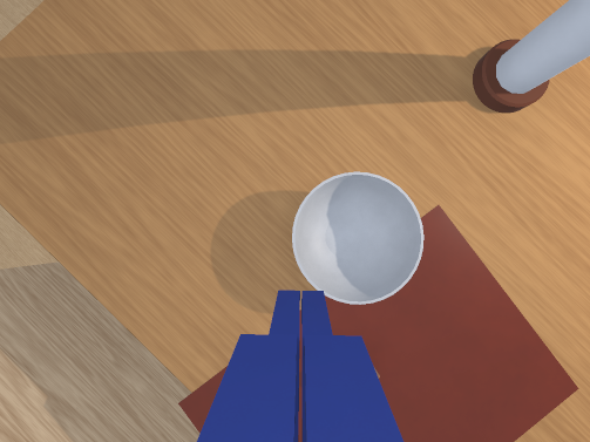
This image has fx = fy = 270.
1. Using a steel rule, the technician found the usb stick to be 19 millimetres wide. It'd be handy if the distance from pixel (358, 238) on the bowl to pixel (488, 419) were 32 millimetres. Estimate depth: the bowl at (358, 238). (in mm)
Its depth is about 343 millimetres.
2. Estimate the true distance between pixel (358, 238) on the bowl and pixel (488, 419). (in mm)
Roughly 287 millimetres.
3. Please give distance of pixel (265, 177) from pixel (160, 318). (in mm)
The distance is about 226 millimetres.
